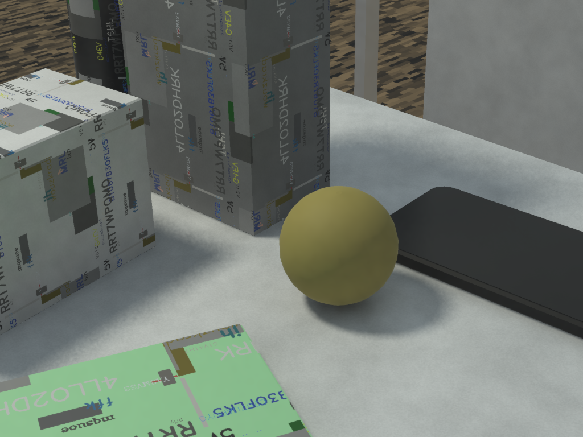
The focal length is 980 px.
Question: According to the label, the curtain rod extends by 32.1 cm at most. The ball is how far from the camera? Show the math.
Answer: True size ≈ 5.3 cm
Edges: (296, 204), (380, 287)
Apparent size = √((380 - 296)² + (287 - 204)²) = 118 px
Depth = focal length · true size / apparent size = 980 · 5.3 / 118 = 44.0 cm
